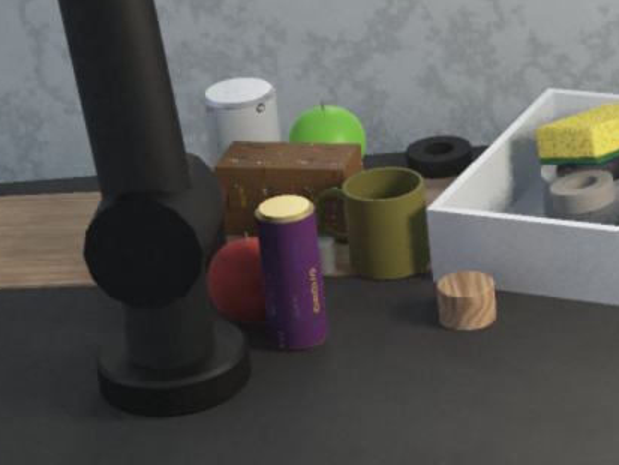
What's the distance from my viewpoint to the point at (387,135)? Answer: 3.26 m
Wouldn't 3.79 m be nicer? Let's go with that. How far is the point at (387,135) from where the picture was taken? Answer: 3.26 m
